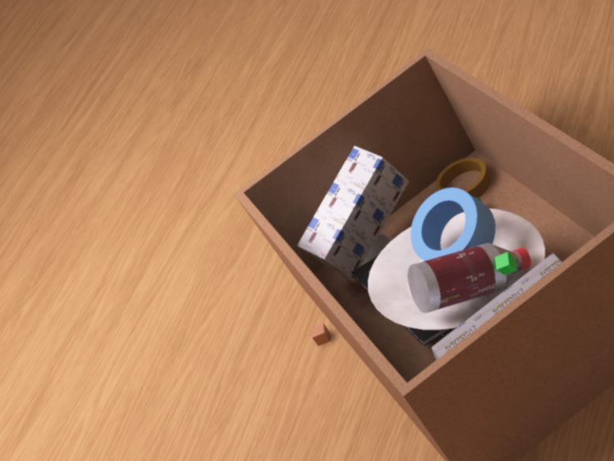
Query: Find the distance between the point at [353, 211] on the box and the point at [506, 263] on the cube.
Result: 0.34 metres
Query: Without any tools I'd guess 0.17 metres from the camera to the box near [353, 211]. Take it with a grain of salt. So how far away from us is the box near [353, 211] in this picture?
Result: 1.76 metres
